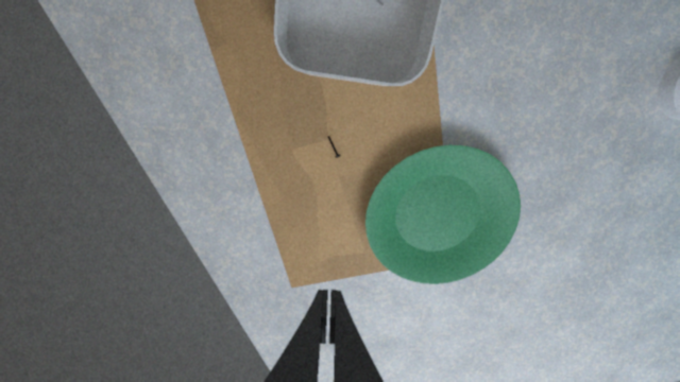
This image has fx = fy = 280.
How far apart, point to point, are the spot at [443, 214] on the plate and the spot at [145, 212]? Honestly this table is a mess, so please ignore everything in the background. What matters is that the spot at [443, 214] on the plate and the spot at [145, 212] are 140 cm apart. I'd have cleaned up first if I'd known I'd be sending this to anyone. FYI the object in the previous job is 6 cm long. 140 cm.
